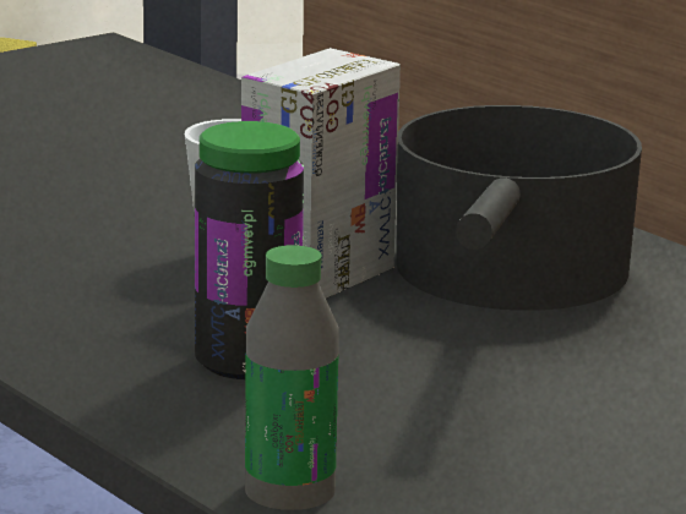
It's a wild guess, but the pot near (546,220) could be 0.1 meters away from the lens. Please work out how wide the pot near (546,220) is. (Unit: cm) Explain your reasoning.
Depth ~ 155.7 cm
Opposite edges: (397, 201), (634, 214)
Size in pixels = sqrt((634 - 397)**2 + (214 - 201)**2) = 237 px
Focal length ~ 2250 px
Real size = depth * size in pixels / focal length = 155.7 * 237 / 2250 = 16.4 cm
